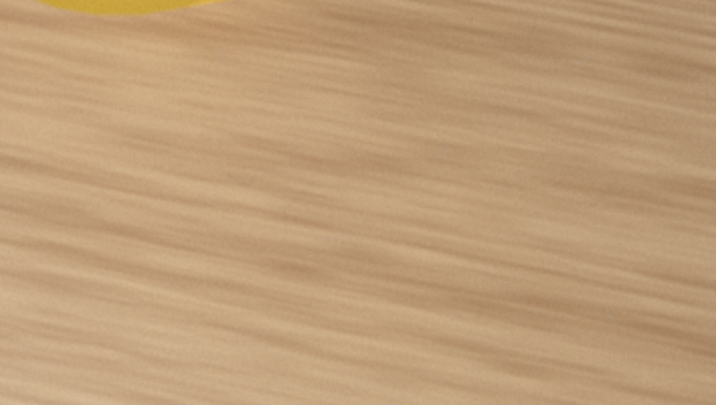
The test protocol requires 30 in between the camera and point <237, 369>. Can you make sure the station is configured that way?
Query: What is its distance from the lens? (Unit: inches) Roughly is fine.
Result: 13 in
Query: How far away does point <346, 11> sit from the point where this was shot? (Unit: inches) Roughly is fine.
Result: 13 in
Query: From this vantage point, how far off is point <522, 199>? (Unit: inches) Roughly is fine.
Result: 13 in
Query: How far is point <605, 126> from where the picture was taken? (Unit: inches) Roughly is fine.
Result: 13 in
